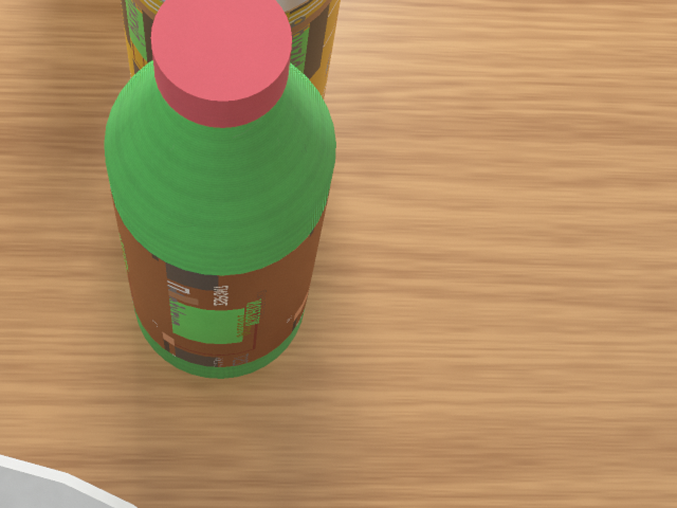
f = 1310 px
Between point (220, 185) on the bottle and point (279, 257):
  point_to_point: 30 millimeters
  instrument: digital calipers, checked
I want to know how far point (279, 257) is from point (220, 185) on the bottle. 30 millimeters.
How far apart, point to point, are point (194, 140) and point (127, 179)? 23 millimeters.
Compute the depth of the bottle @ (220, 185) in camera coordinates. 234 millimeters.
